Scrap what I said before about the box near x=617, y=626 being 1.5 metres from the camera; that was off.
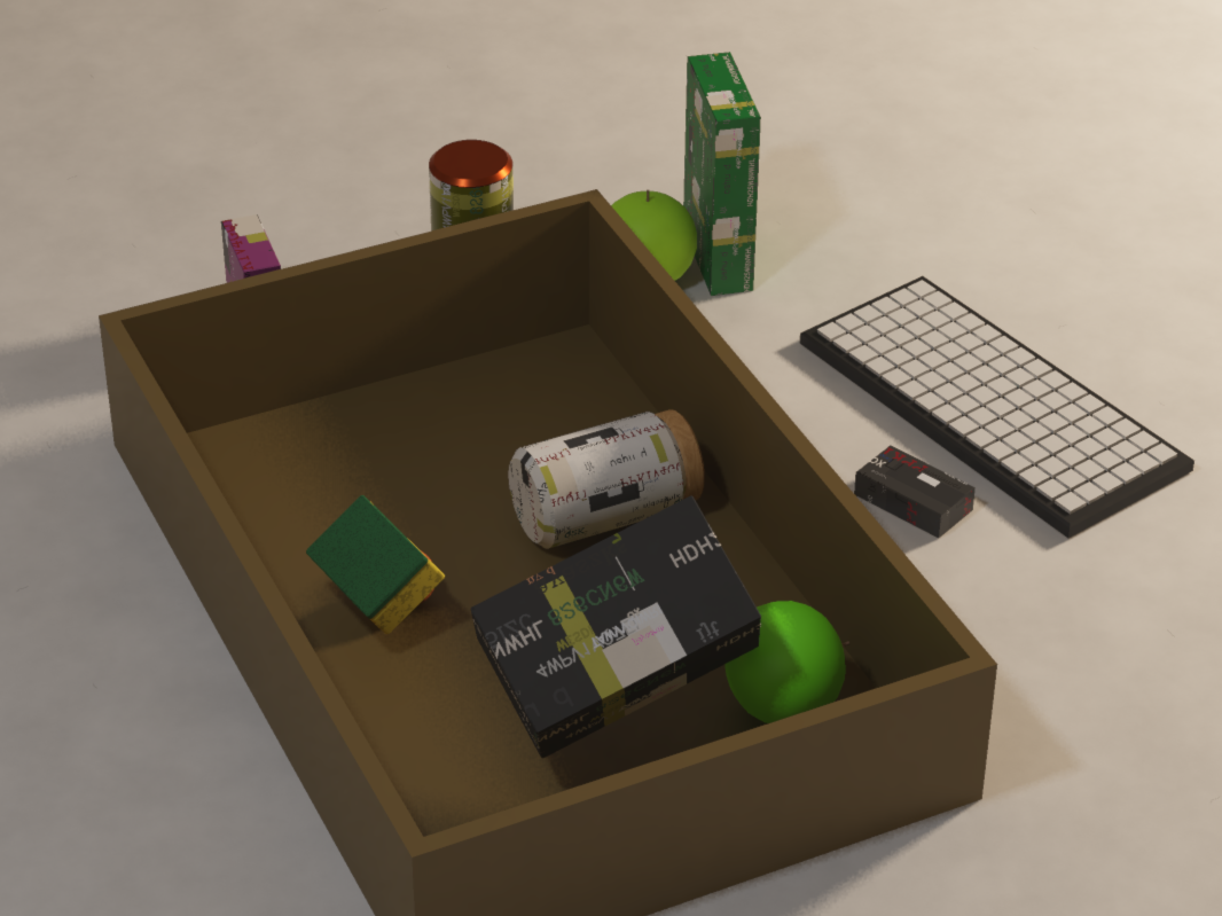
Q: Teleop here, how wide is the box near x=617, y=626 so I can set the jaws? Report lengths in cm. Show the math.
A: Distance from the camera ≈ 195.2 cm
Endpoints: (580, 552), (656, 698)
Size in pixels = √((656 - 580)² + (698 - 552)²) = 165 px
Focal length ≈ 3030 px
Physical size = distance from the camera · size in pixels / focal length = 195.2 · 165 / 3030 = 10.6 cm
